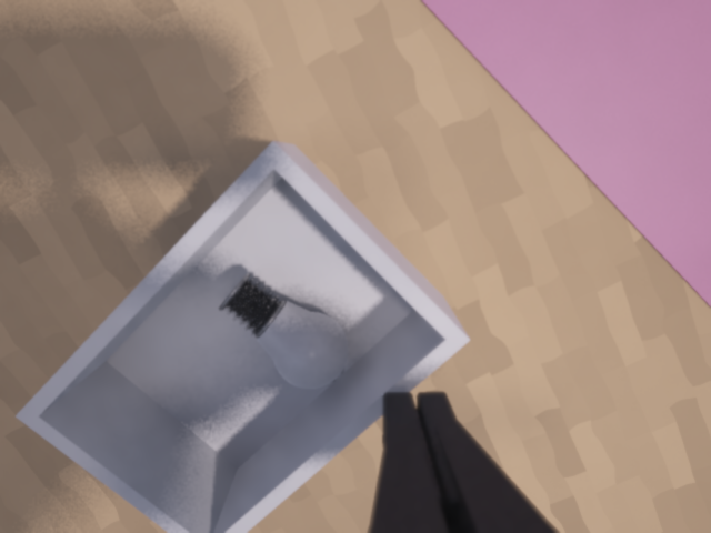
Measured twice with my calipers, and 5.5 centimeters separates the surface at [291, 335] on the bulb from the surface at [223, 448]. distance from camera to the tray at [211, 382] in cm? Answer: 13.5 centimeters
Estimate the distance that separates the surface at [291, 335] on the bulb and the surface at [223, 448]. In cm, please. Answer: 5.5 centimeters
